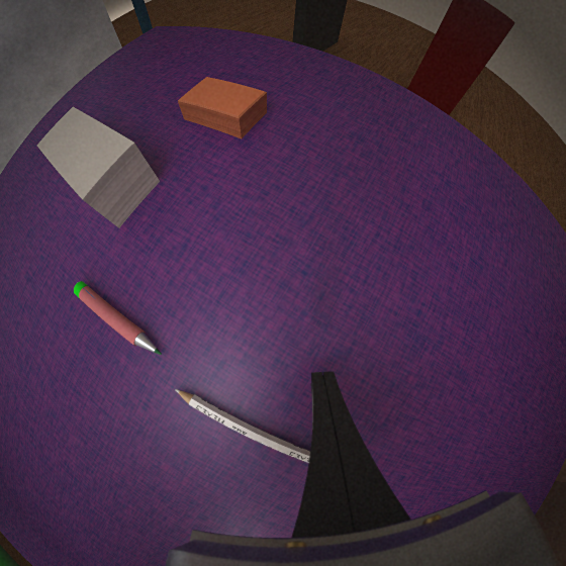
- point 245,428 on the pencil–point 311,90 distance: 28.4 cm.
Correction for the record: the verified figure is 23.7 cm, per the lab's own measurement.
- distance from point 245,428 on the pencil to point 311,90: 23.7 cm.
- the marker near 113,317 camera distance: 11.4 cm.
